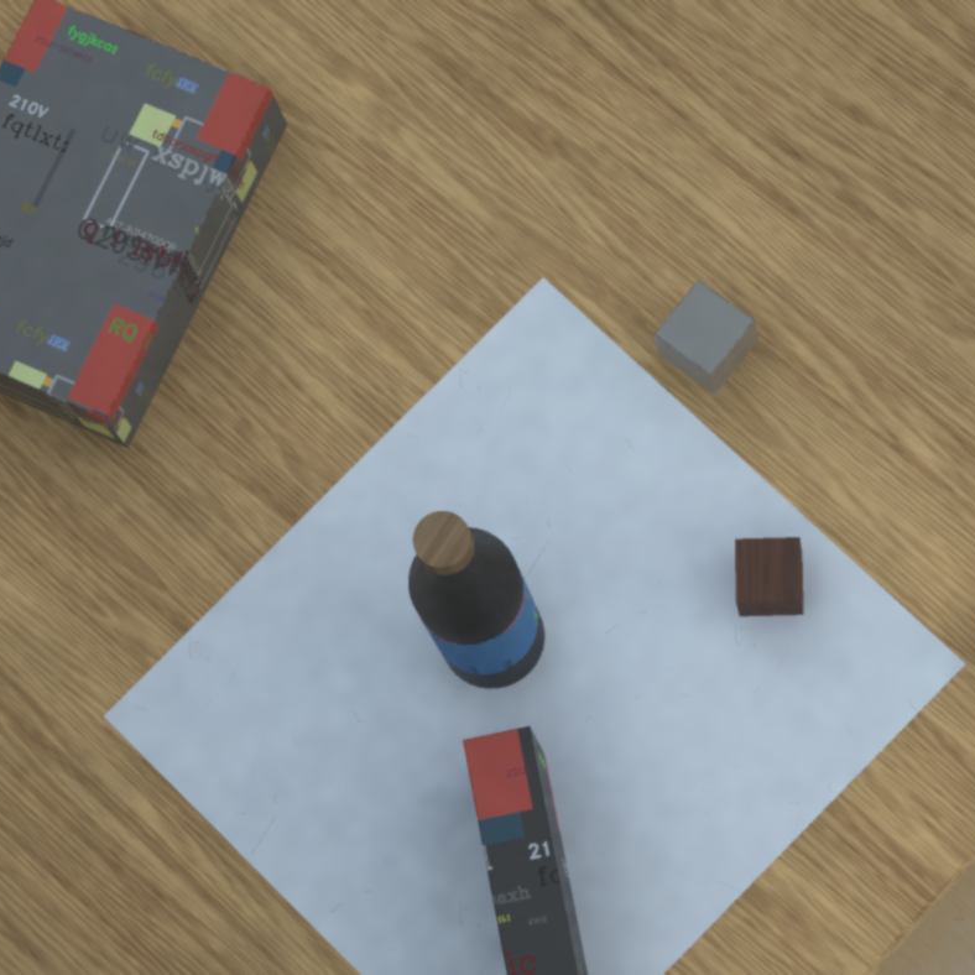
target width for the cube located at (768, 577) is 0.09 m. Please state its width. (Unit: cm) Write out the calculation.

Distance ≈ 219.3 cm
Edge pixels: (735, 577), (802, 576)
Span in the image = √((802 − 735)² + (577 − 576)²) = 67 px
Focal length ≈ 3940 px
Physical span = distance × span in the image / focal length = 219.3 × 67 / 3940 = 3.7 cm
